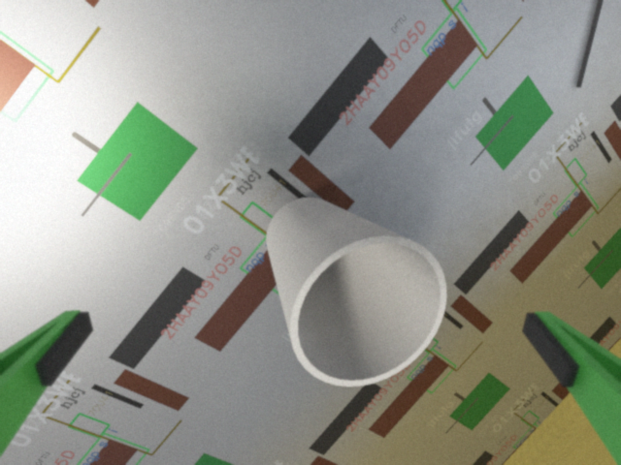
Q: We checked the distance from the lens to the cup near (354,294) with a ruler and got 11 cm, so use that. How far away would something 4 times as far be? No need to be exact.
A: 44 cm
